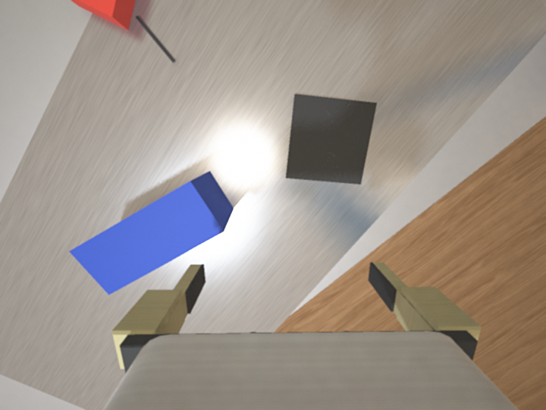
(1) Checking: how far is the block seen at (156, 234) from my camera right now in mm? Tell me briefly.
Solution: That's 177mm.
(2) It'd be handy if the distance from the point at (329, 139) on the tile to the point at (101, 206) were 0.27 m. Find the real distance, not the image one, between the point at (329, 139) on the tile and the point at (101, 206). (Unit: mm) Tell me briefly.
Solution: approx 248mm
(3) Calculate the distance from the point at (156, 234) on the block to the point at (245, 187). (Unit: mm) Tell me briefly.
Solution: 96mm or so.
